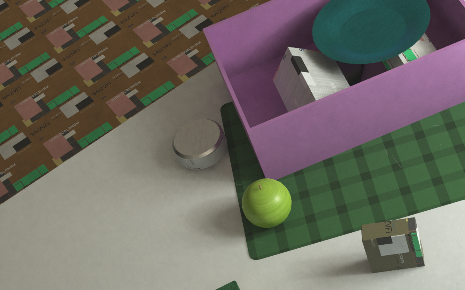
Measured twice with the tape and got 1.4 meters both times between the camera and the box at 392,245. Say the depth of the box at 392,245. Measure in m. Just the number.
1.4

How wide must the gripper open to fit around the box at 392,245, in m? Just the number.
0.08

